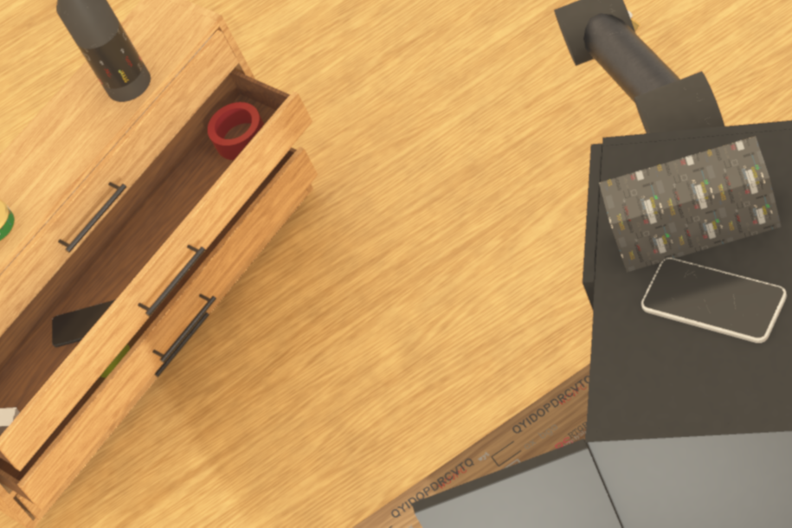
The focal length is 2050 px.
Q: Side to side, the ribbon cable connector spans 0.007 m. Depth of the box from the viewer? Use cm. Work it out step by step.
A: True size ≈ 11.0 cm
Edge pixels: (677, 159), (704, 249)
Size in pixels = √((704 − 677)² + (249 − 159)²) = 94 px
Distance = focal length × true size / size in pixels = 2050 × 11.0 / 94 = 239.9 cm
